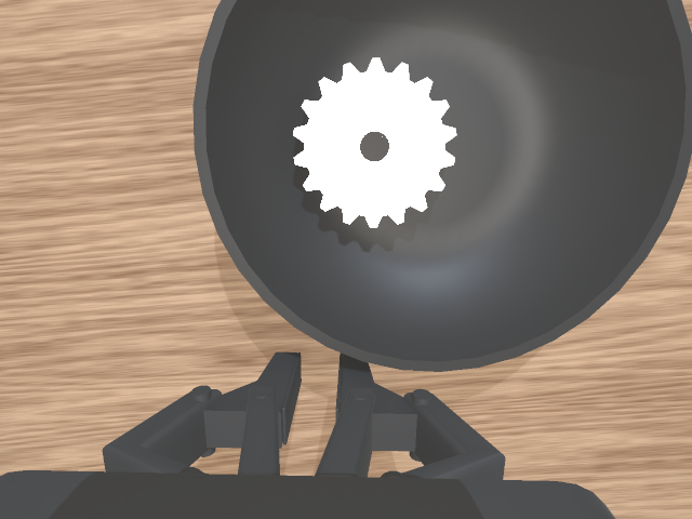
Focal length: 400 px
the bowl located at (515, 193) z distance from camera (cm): 12.4
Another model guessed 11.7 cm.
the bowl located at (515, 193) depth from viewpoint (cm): 12.4
